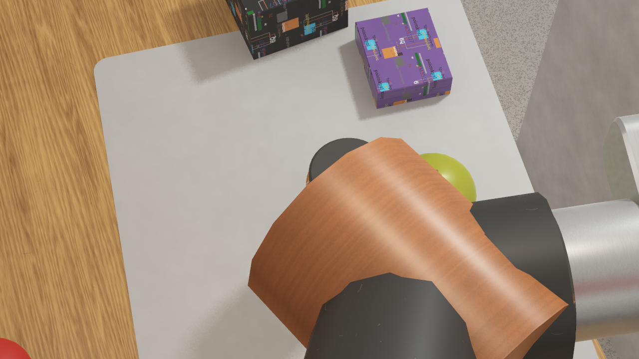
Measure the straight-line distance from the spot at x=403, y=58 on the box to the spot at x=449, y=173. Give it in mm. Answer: 153
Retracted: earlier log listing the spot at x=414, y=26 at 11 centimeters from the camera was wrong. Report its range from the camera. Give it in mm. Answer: 956
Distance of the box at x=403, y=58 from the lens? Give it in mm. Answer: 939
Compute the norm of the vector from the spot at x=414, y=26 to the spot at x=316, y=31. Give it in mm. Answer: 95
